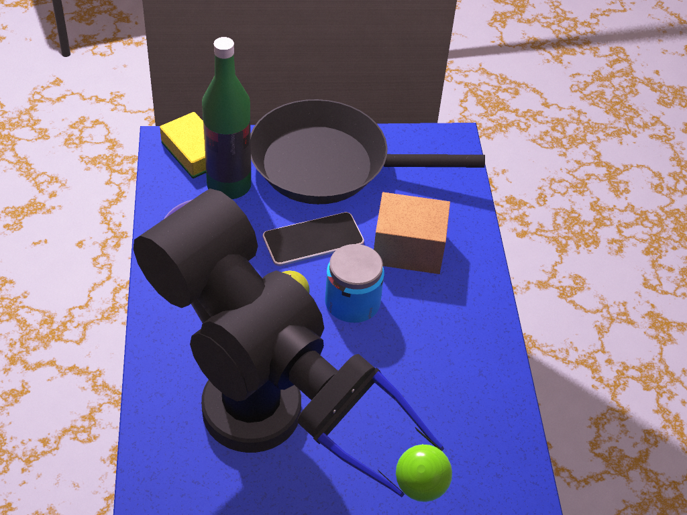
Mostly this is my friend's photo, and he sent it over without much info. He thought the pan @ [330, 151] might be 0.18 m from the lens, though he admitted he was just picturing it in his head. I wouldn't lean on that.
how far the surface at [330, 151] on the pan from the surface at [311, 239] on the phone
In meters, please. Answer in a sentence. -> The Euclidean distance from the surface at [330, 151] on the pan to the surface at [311, 239] on the phone measures 0.21 m.
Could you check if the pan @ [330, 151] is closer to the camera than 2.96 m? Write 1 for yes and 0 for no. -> 1
